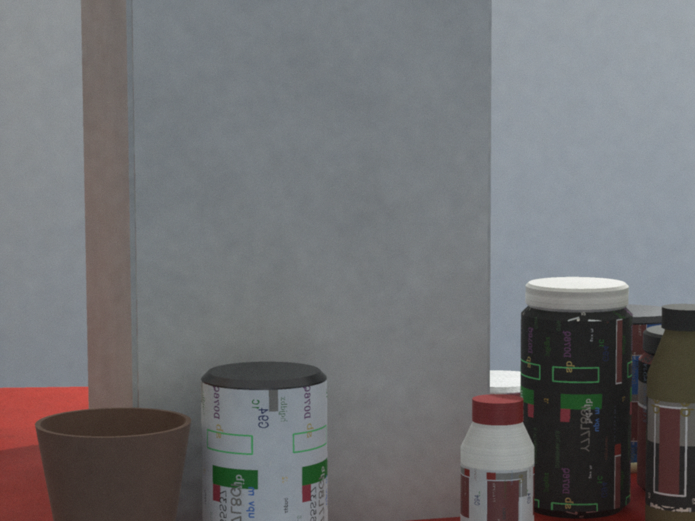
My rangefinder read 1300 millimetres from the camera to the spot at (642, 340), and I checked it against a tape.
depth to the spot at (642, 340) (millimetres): 1300
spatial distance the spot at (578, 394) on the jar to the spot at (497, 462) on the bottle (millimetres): 116
